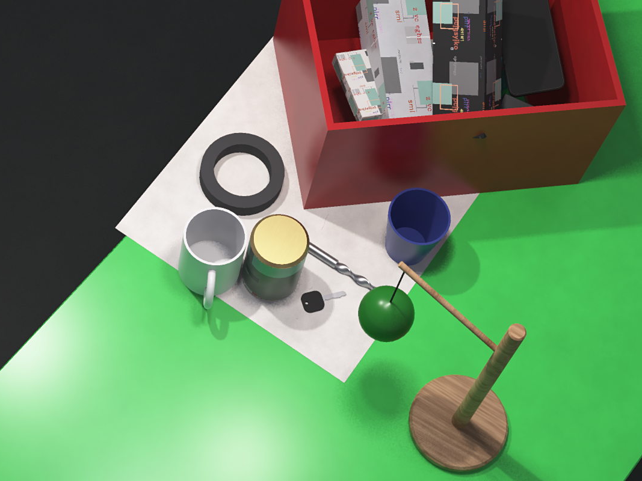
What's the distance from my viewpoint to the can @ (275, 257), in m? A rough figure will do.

Around 2.1 metres.

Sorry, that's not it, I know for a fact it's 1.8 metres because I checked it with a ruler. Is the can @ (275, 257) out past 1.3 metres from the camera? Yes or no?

Yes.

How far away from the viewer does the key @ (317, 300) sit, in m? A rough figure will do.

Around 1.9 metres.

